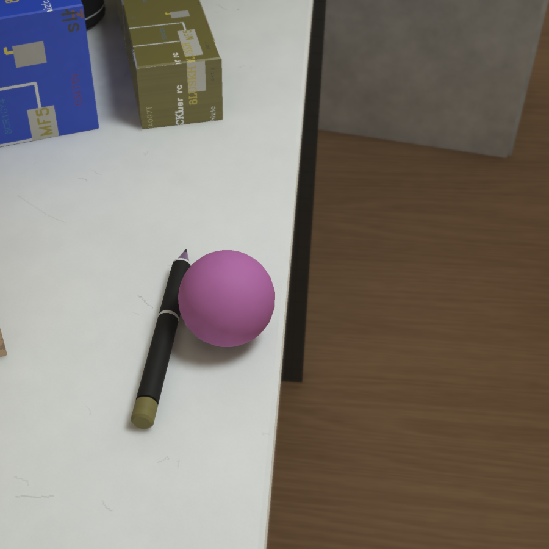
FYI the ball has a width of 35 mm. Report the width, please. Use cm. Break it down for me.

Actual size ≈ 3.5 cm (from the question)
So the width is 3.5 cm.
